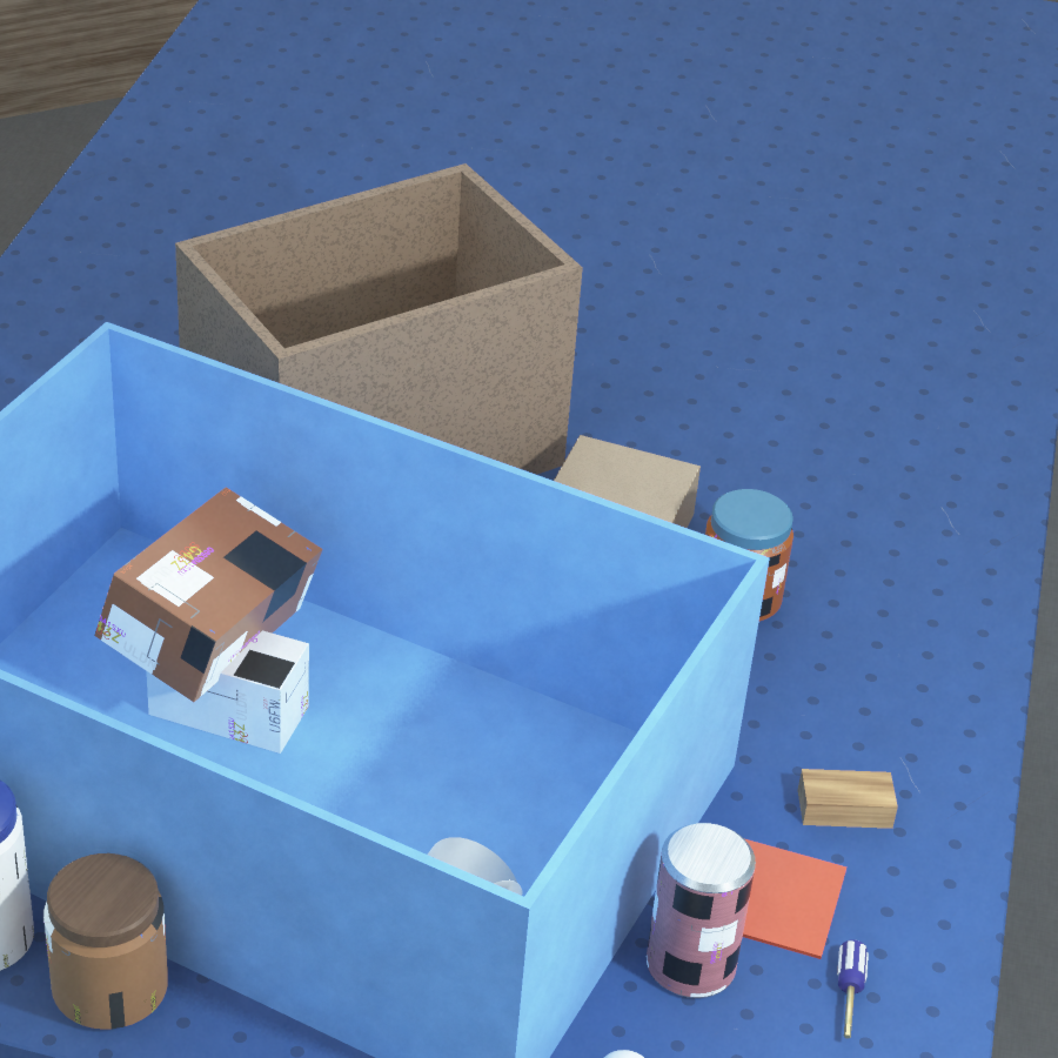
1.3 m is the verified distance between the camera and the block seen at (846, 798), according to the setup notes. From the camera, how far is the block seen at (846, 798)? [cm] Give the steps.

Distance from the camera ≈ 130.0 cm, as given
So the depth is 130.0 cm.
